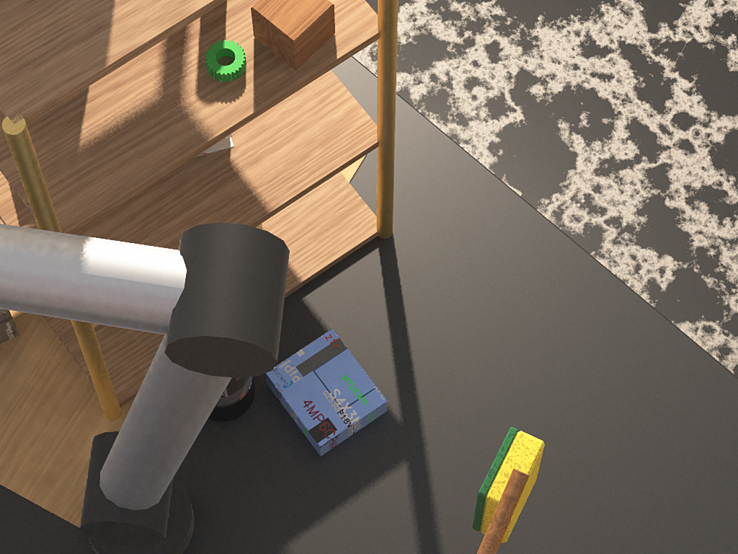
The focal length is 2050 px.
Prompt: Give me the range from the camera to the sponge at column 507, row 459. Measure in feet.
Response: 4.7

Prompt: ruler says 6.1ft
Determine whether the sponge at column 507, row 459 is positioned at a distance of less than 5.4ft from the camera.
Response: no

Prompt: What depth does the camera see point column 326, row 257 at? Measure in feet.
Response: 8.3

